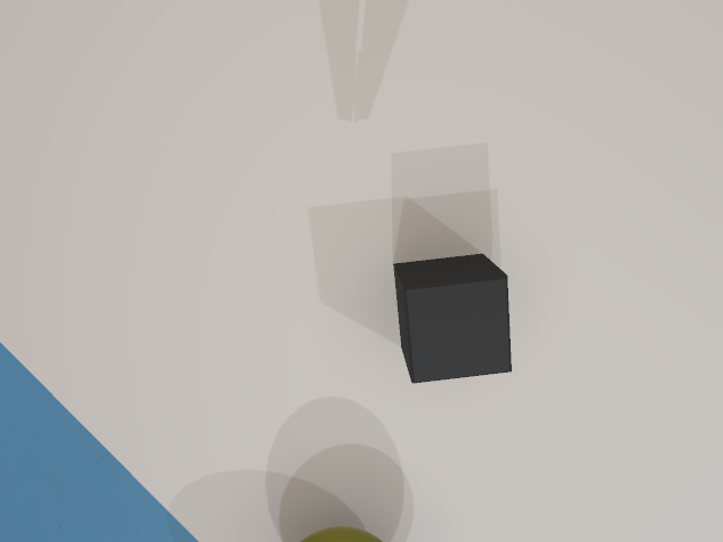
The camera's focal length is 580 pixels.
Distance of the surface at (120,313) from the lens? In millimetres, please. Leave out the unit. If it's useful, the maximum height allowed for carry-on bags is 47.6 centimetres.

236

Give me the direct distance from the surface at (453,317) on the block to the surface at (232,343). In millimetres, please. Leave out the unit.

96

